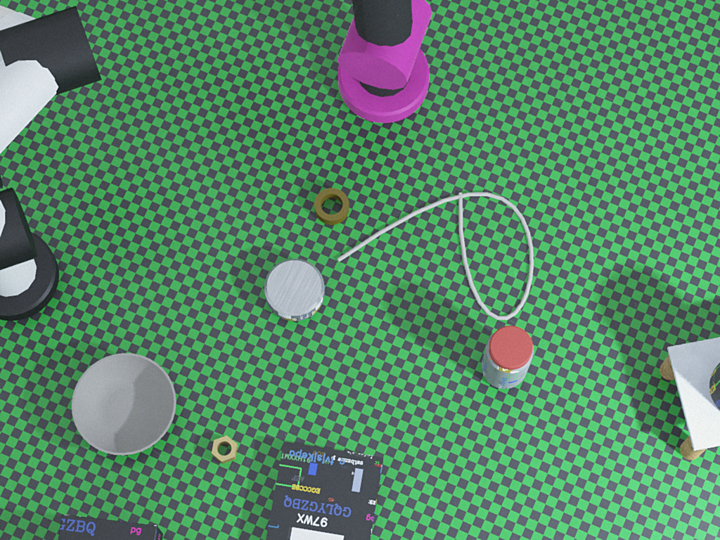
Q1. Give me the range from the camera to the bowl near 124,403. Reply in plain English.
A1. It's roughly 2.33 m from the lens.

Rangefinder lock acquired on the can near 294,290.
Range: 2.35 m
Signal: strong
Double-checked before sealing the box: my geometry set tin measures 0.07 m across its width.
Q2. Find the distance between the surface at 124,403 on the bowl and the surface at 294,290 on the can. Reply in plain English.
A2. 0.29 m

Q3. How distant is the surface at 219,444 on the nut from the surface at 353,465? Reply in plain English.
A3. 0.19 m

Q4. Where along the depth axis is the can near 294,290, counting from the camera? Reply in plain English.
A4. 2.35 m, as you mentioned.

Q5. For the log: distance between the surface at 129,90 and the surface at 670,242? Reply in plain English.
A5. Straight line: 0.83 m.

